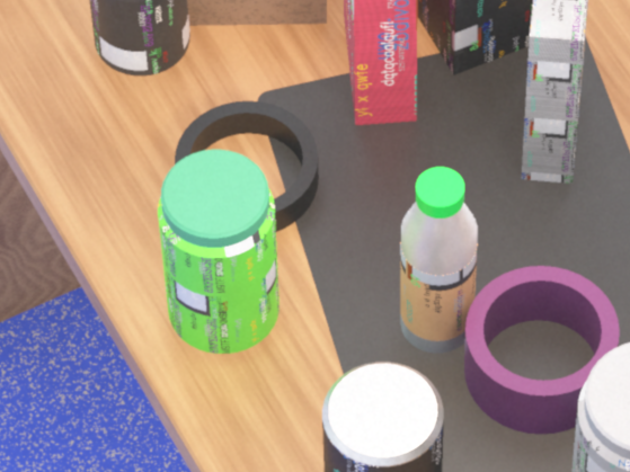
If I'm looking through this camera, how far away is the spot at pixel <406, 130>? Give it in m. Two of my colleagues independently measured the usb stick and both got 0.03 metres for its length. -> 2.26 metres.
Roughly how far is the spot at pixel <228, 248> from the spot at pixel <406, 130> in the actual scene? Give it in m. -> 0.24 metres.
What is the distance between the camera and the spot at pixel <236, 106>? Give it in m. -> 2.25 metres.
